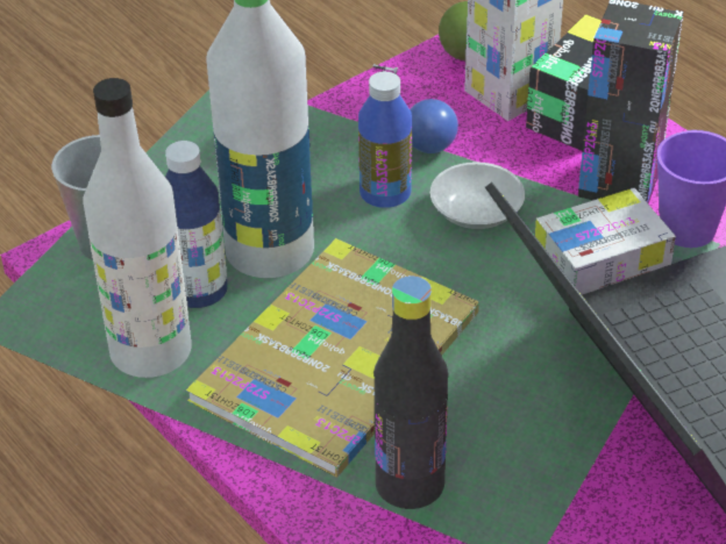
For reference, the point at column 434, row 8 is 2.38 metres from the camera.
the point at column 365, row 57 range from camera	2.3 metres
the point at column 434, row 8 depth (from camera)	2.38 metres
